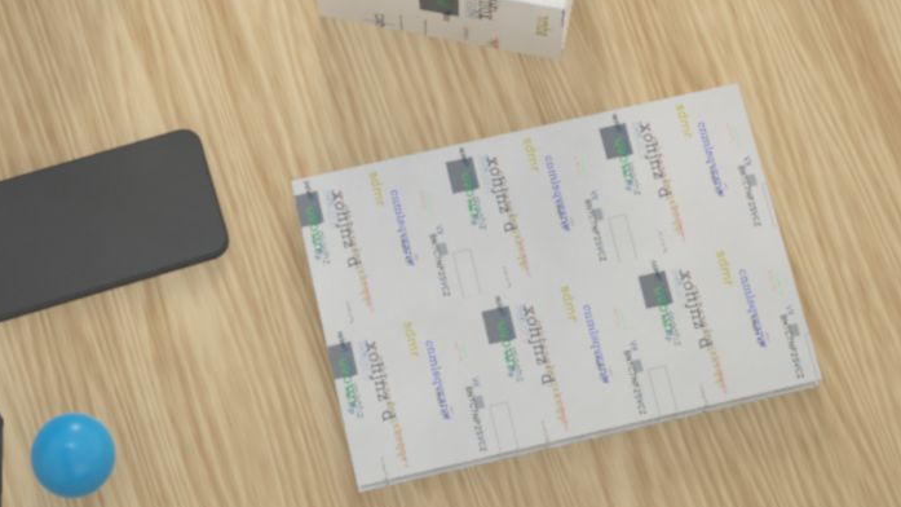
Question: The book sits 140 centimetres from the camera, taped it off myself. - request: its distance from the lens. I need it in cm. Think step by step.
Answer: Depth = 140.0 cm (given)
There's nothing to calculate: the depth is 140.0 cm.
